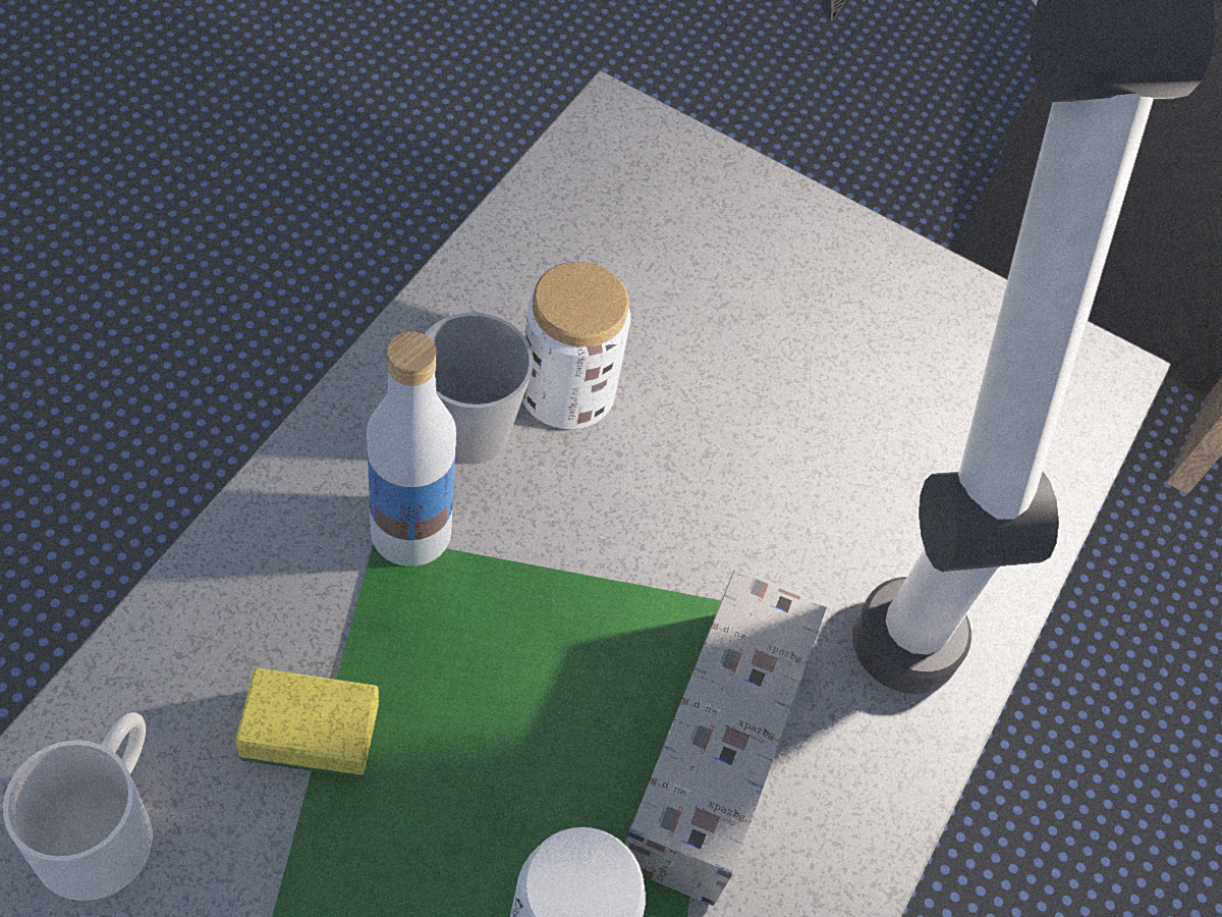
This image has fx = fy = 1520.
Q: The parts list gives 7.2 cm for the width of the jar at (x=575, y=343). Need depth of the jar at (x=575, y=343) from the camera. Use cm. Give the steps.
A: Actual size = 7.2 cm (as stated)
Edges: (527, 340), (623, 350)
Apparent size = sqrt((623 - 527)^2 + (350 - 340)^2) = 97 px
Distance = focal length * actual size / apparent size = 1520 * 7.2 / 97 = 112.8 cm
